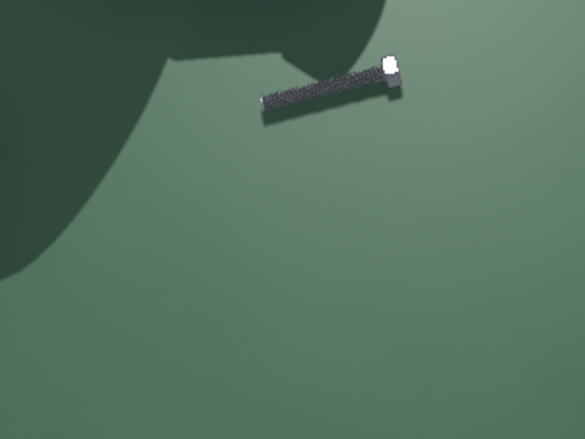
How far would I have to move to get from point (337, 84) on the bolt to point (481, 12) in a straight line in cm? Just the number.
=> 4.5
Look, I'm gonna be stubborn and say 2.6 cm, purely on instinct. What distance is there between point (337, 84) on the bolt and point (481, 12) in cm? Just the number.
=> 4.5
